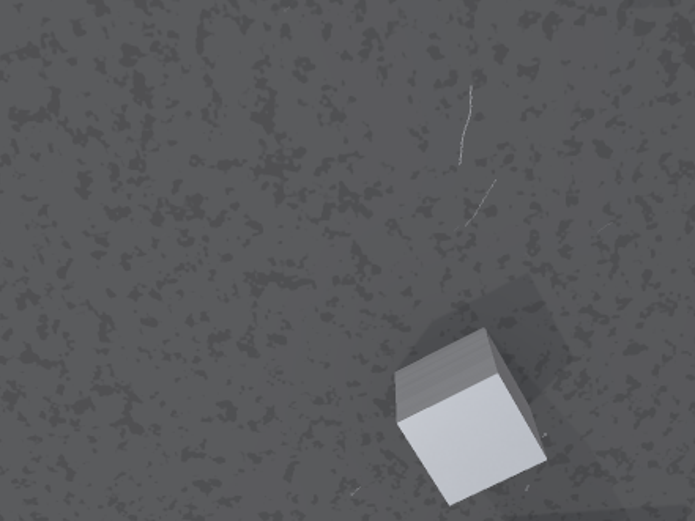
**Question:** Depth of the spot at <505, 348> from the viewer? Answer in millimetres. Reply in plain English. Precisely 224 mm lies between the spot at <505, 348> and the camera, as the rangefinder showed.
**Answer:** It's 224 mm.

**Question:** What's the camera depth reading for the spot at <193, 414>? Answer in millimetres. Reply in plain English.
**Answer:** It's 234 mm away.

